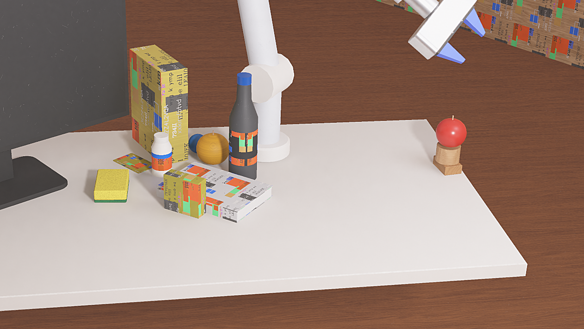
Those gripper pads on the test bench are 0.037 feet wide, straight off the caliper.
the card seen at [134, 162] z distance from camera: 7.3 feet.
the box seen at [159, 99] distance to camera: 7.1 feet.
